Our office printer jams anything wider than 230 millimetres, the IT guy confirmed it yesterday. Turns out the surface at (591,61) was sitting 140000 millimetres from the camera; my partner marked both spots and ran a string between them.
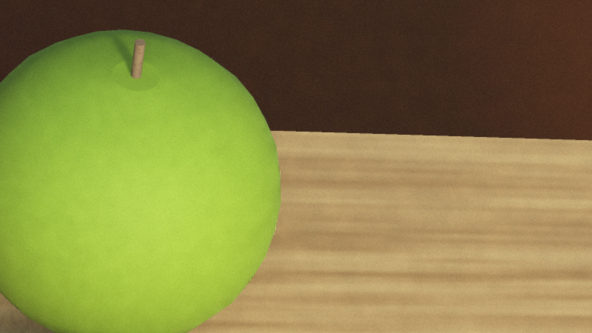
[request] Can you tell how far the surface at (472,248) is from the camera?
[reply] ~535 millimetres
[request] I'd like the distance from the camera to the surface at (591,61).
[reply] About 1859 millimetres, going by the photo. Is 140000 millimetres a typo?
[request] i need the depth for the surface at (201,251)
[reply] ~448 millimetres
